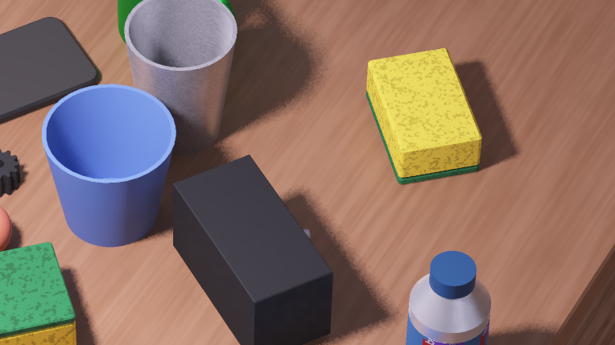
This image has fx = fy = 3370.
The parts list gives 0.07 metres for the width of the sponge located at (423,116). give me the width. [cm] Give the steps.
True size ≈ 7.0 cm, as given
There's nothing to calculate: the width is 7.0 cm.
